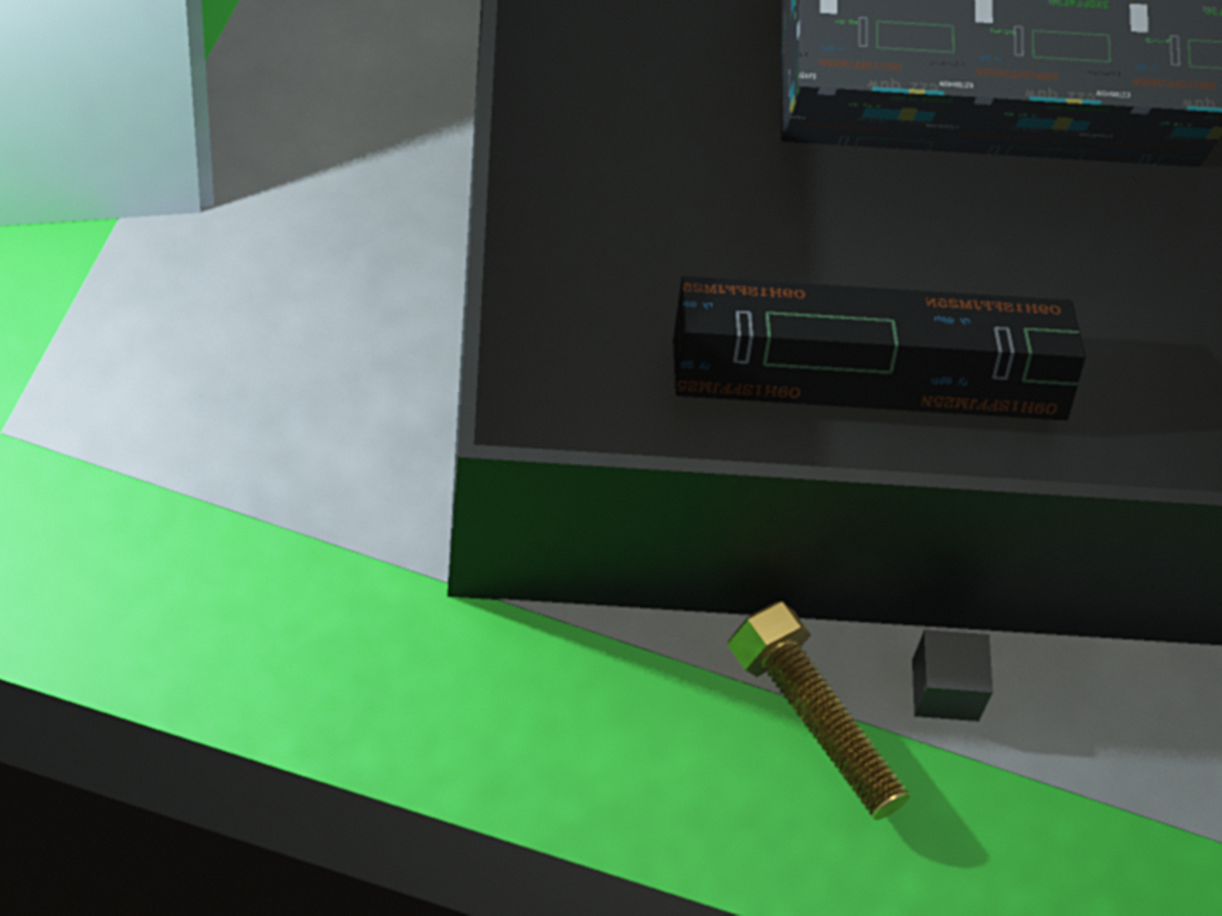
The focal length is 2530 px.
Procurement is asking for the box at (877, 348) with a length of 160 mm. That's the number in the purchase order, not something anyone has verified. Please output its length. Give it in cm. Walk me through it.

Depth ≈ 117.5 cm
Edge pixels: (673, 335), (1084, 361)
Size in pixels = √((1084 − 673)² + (361 − 335)²) = 412 px
Real size = depth × size in pixels / focal length = 117.5 × 412 / 2530 = 19.1 cm
